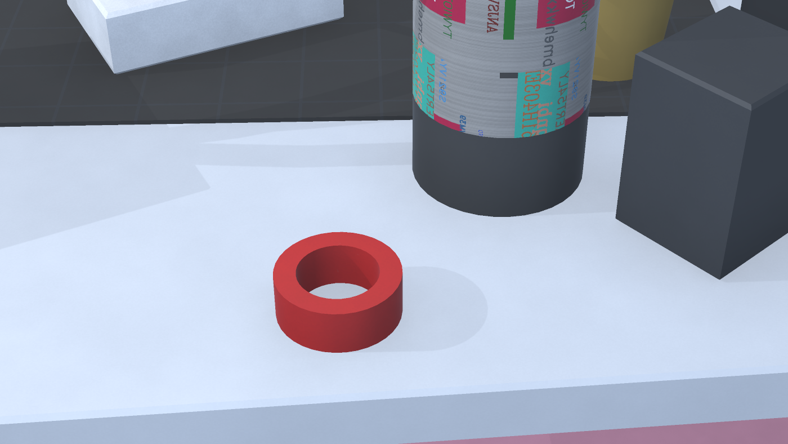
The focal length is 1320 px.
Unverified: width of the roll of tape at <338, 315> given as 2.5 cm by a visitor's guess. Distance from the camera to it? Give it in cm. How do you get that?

Physical size: about 4.8 cm
Edge pixels: (274, 292), (402, 292)
Size in pixels = 402 - 274 = 128 px
Distance from the camera = focal length * physical size / size in pixels = 1320 * 4.8 / 128 = 49.5 cm
